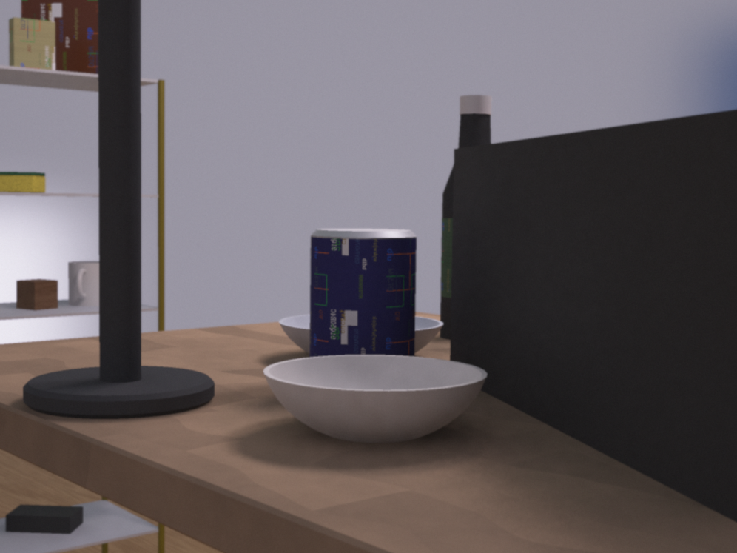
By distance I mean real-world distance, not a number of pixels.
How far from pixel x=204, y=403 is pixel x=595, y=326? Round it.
About 25 cm, straight-line.
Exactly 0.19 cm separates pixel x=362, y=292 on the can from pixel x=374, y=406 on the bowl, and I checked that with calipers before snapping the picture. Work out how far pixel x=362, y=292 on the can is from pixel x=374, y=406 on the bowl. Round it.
Roughly 18 cm. The 0.19 cm figure must have the wrong number or unit.
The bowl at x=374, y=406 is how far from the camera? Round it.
Approximately 54 cm.
